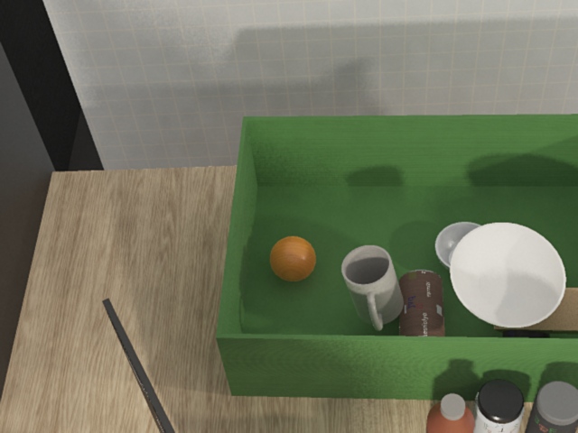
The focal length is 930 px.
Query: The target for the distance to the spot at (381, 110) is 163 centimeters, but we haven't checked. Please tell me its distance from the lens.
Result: About 191 centimeters
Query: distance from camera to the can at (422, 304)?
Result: About 136 centimeters
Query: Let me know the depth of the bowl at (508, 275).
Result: About 134 centimeters
